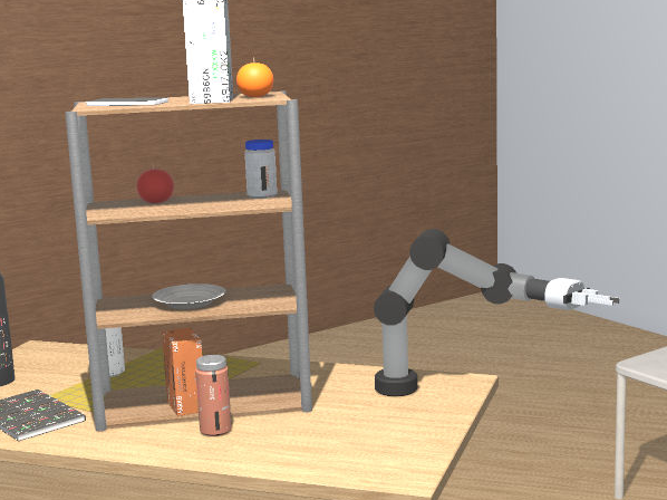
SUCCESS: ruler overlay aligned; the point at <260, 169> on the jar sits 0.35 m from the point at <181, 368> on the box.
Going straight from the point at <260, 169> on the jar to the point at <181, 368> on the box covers 0.35 m.
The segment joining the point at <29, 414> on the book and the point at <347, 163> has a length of 2.79 m.
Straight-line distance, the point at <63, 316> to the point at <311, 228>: 1.08 m.
